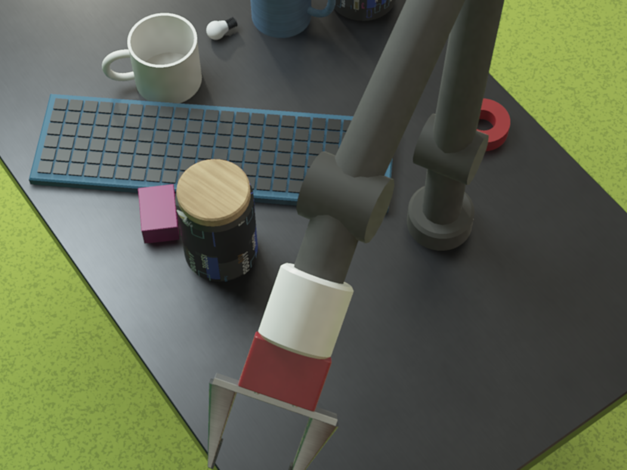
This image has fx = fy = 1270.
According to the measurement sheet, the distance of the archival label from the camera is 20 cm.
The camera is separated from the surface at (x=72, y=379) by 208 cm.
